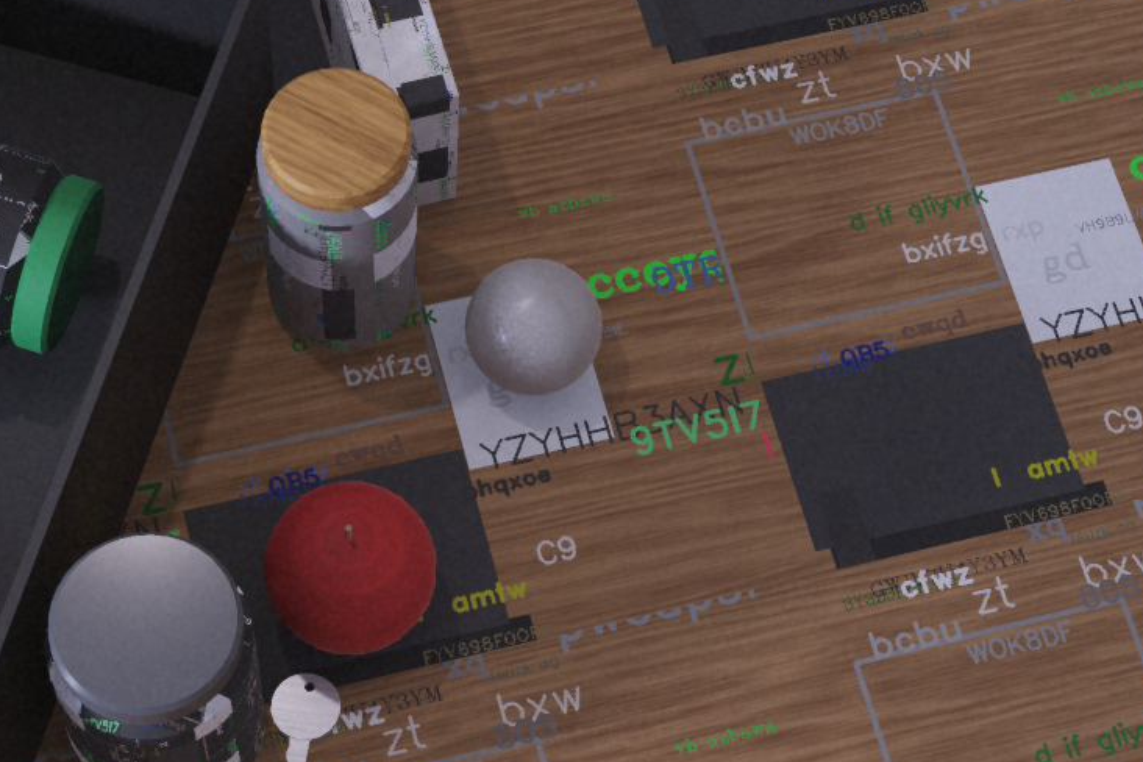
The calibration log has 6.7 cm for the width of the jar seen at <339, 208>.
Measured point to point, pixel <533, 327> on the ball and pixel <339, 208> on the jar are 11.8 cm apart.
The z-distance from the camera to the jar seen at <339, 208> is 128.1 cm.
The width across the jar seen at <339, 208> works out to 6.7 cm.
